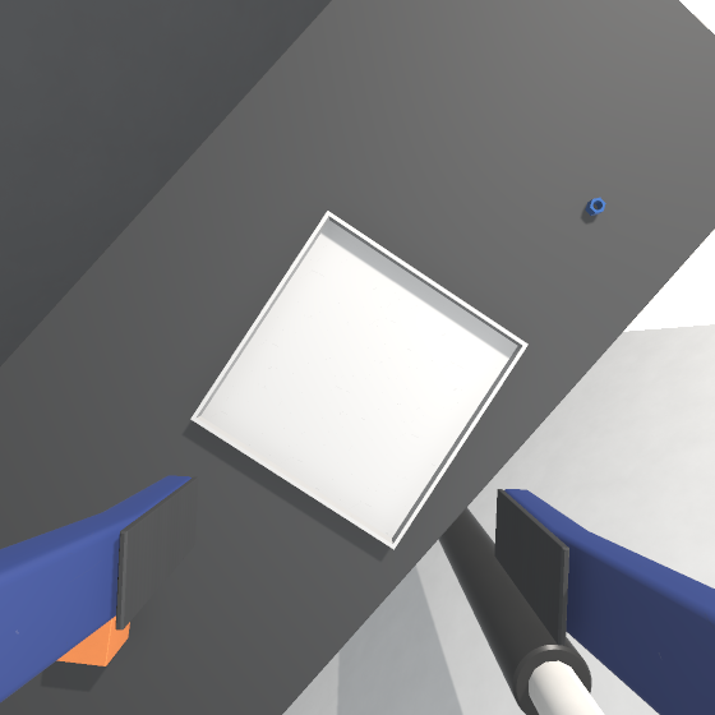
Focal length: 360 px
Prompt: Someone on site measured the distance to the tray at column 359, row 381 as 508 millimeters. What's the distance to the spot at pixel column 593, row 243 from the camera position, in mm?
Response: 517 millimeters.

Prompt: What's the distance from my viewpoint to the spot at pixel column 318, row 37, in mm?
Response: 505 millimeters.

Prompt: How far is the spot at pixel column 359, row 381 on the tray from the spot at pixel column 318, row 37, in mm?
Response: Straight line: 490 millimeters.

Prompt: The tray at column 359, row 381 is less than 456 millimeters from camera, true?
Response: no

